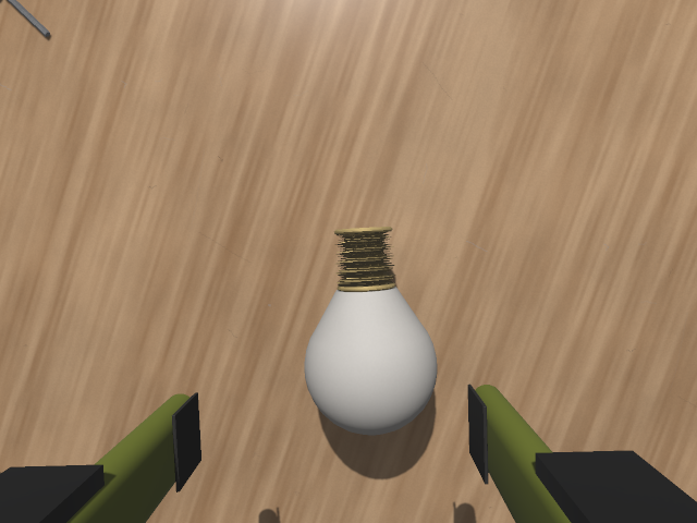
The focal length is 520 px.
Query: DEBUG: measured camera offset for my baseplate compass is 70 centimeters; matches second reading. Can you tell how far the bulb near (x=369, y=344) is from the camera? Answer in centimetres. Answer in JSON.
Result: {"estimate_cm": 19.8}
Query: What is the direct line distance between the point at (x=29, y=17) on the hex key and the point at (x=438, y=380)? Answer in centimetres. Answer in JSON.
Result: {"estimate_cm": 26.2}
